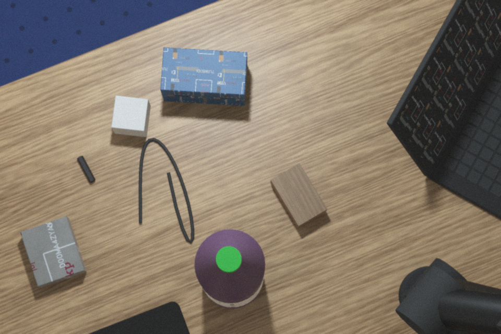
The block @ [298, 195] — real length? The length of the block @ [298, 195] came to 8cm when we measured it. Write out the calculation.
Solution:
Physical size = 8.0 cm (from the question)
Answer: 8.0 cm
